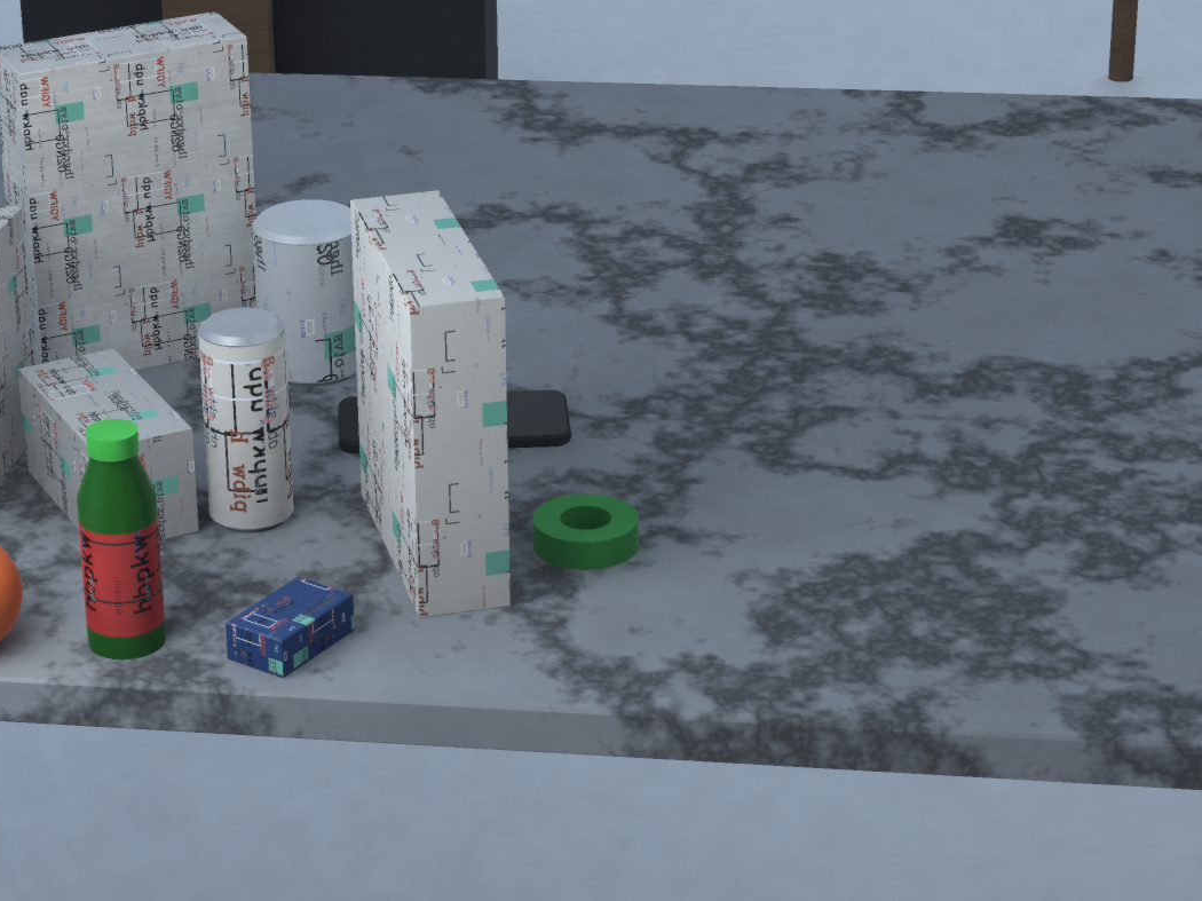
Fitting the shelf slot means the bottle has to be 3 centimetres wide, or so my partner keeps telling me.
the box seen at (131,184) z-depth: 236 centimetres
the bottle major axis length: 14 centimetres
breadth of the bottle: 4 centimetres
